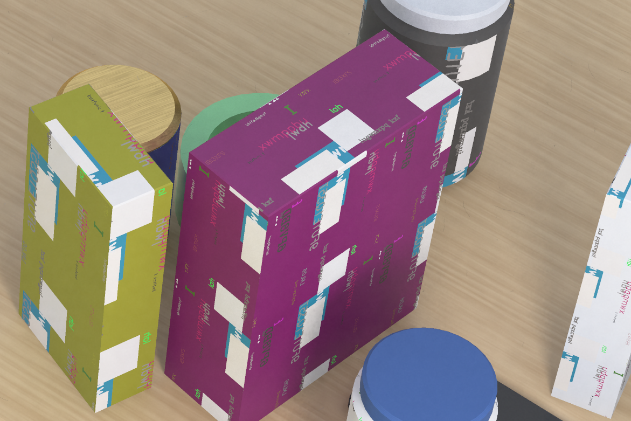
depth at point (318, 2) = 1.9 meters.
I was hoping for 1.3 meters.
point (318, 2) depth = 1.9 meters.
